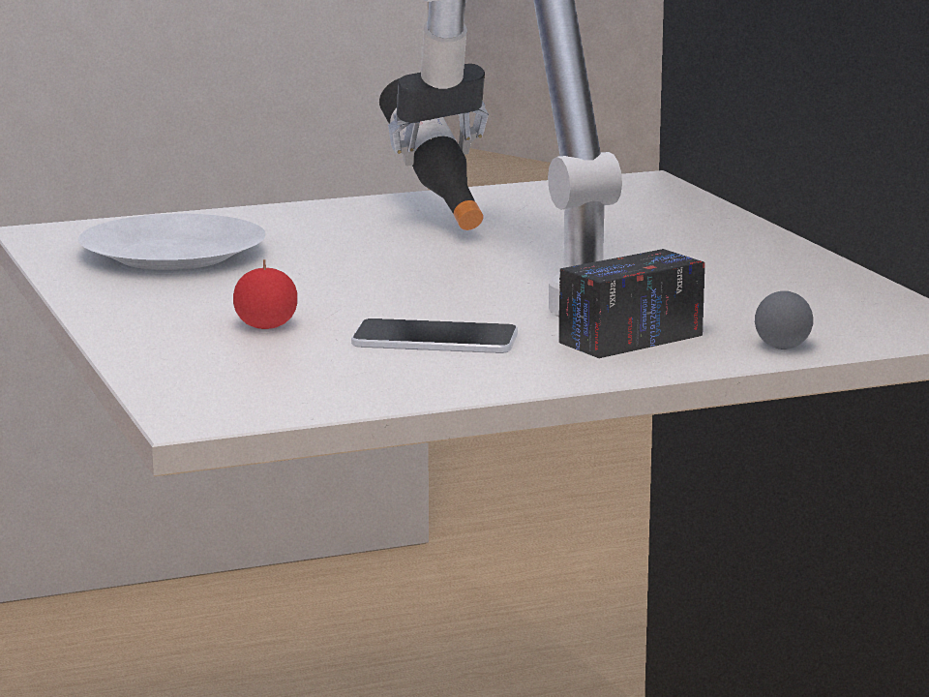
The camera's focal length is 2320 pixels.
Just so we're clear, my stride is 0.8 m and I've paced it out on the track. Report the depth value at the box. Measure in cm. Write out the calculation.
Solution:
Actual size ≈ 9.3 cm
Edge pixels: (623, 257), (640, 348)
Size in pixels = sqrt((640 - 623)^2 + (348 - 257)^2) = 93 px
Distance = focal length * actual size / size in pixels = 2320 * 9.3 / 93 = 232.0 cm
